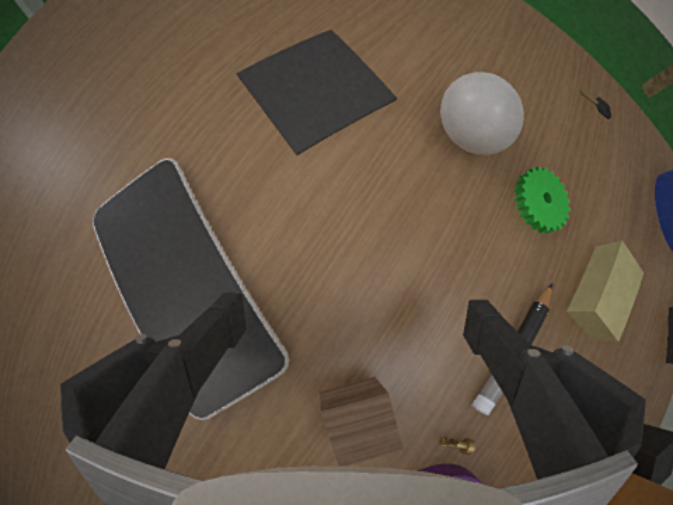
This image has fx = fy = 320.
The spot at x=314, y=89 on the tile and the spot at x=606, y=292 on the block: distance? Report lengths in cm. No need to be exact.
26
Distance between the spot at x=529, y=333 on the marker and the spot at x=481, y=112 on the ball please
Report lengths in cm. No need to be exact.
14
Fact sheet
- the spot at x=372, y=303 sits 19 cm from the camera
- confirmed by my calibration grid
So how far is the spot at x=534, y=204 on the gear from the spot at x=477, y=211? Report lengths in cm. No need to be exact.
5
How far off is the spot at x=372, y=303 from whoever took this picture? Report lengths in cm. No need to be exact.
19
